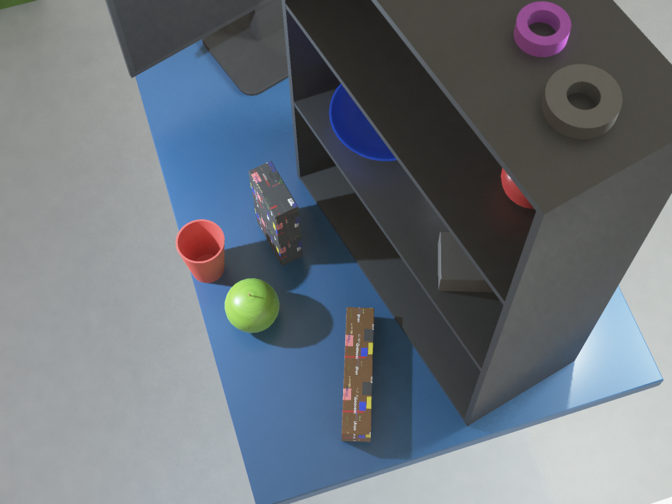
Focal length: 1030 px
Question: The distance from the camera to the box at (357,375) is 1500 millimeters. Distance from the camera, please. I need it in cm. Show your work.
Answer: Depth = 150.0 cm, as given
No estimate is needed, so the answer is 150.0 cm.
